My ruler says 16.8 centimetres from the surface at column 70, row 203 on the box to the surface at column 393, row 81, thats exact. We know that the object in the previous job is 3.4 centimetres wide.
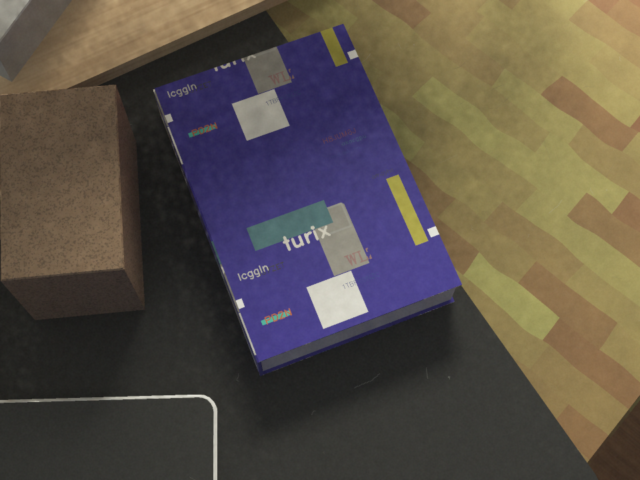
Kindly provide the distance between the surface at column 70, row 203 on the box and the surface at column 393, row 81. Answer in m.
0.168
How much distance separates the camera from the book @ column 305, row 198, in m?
0.471
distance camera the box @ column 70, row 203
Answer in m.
0.435
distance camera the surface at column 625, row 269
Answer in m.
0.49
